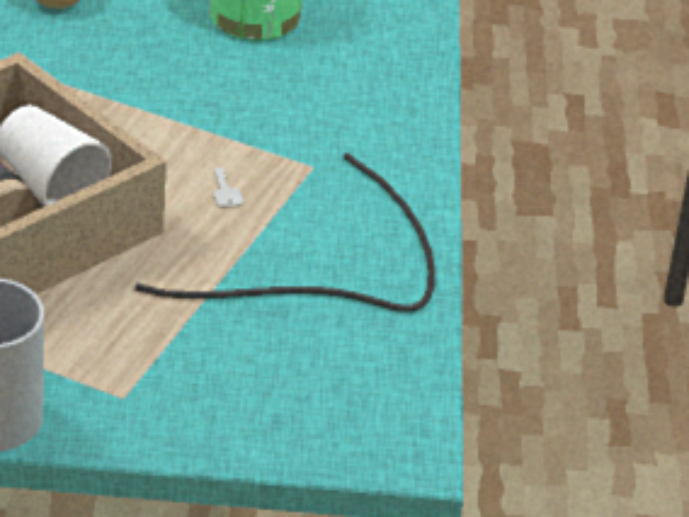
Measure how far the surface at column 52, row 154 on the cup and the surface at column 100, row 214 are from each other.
Approximately 6 centimeters.
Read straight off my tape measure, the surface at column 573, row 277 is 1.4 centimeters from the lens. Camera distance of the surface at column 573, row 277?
About 360 centimeters, going by the photo. Is 1.4 centimeters a typo?
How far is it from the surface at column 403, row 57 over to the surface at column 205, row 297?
Approximately 41 centimeters.
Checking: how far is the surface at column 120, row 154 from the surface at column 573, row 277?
Approximately 155 centimeters.
